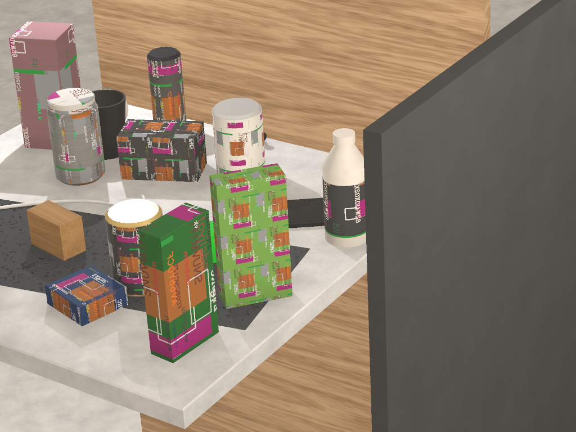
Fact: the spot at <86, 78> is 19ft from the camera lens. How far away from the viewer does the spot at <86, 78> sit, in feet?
19
